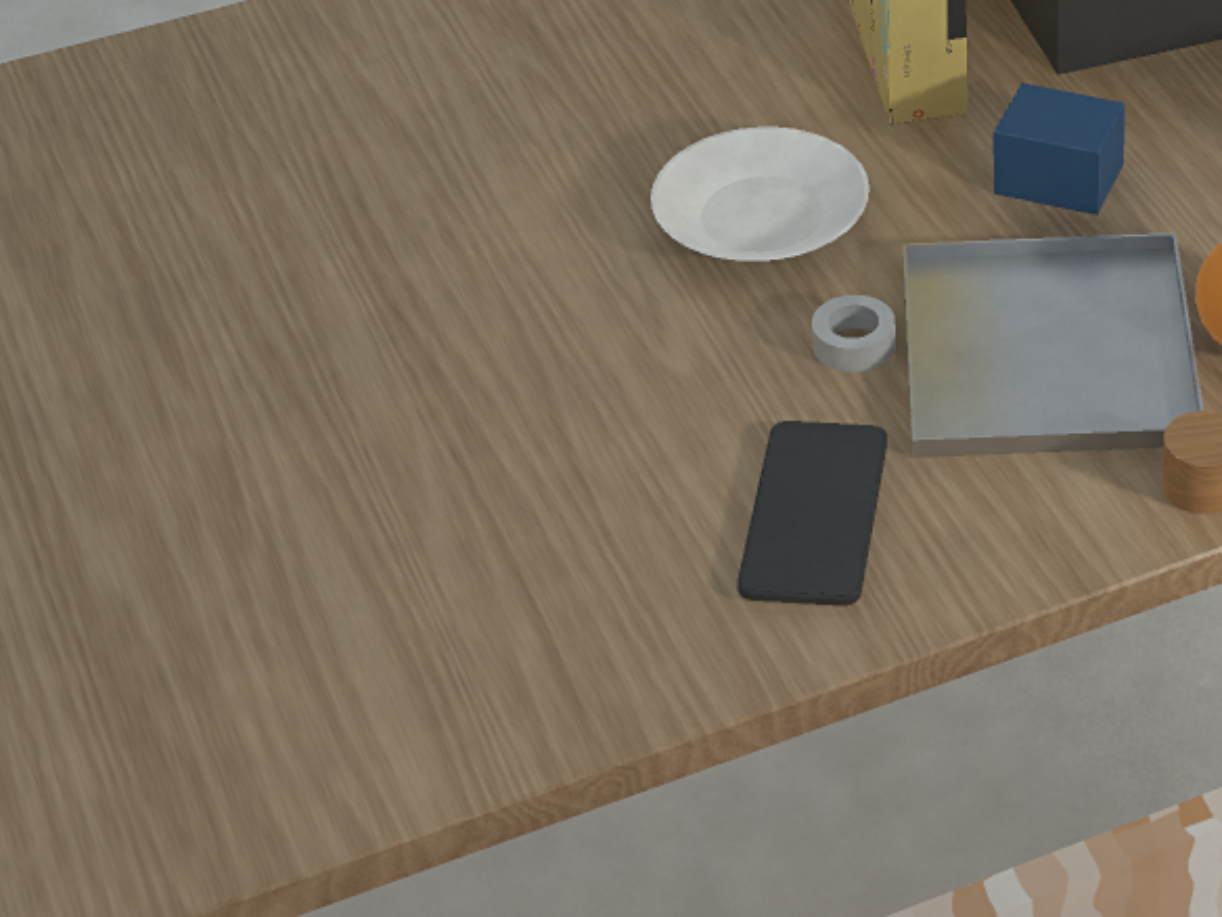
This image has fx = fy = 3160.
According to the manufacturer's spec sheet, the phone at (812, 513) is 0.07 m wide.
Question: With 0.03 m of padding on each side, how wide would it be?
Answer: 0.13 m

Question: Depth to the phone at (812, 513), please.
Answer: 1.85 m

